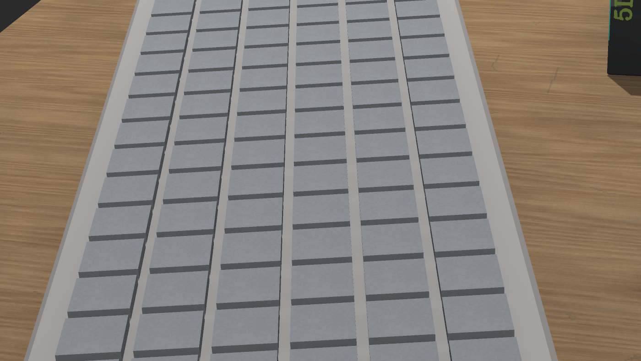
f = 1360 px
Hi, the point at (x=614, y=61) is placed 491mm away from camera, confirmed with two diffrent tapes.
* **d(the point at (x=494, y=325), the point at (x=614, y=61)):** 191mm
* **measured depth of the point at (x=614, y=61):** 491mm
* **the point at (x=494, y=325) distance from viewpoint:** 329mm
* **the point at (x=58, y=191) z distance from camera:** 441mm
